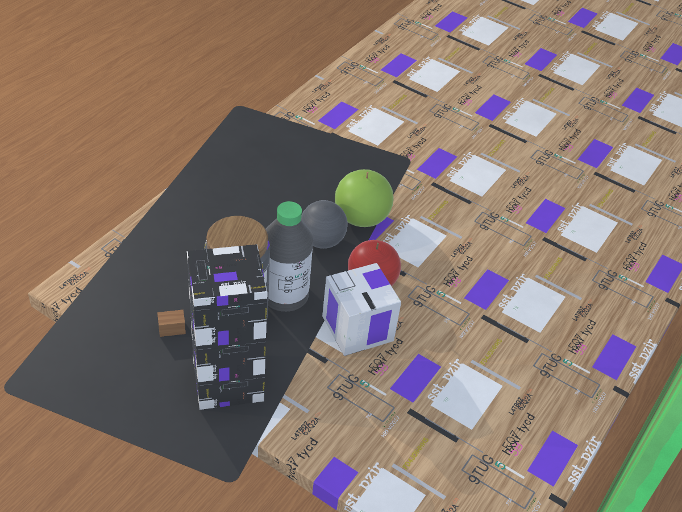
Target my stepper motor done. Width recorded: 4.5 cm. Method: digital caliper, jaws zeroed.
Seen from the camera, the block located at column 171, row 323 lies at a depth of 113.7 cm.
